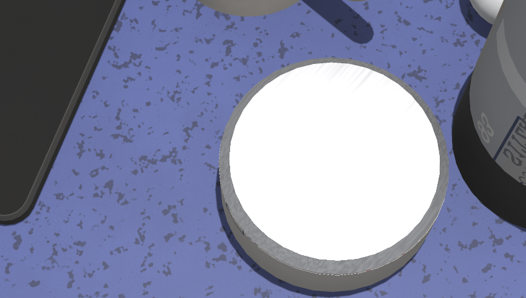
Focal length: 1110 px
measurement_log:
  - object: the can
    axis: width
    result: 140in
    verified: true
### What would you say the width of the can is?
I think there's been a mix-up: it looks like 3.3in, not 140in.

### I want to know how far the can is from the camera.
Depth: 15.8in.

